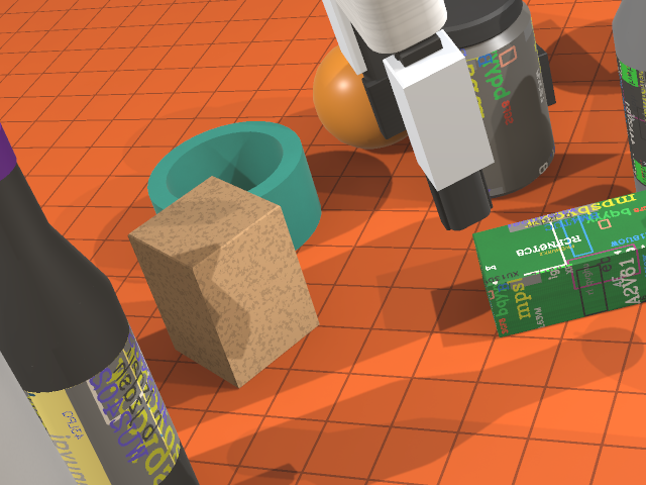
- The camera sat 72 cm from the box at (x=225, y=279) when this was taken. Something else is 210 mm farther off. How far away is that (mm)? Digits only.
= 930
